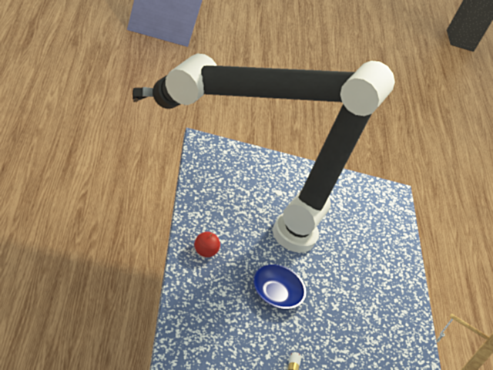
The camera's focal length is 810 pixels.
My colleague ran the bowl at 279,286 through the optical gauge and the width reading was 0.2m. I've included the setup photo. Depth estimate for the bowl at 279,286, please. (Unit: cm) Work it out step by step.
Real size ≈ 20.0 cm (your figure)
Opposite edges: (255, 274), (304, 298)
Apparent size = √((304 - 255)² + (298 - 274)²) = 55 px
Depth = focal length · real size / apparent size = 810 · 20.0 / 55 = 294.5 cm
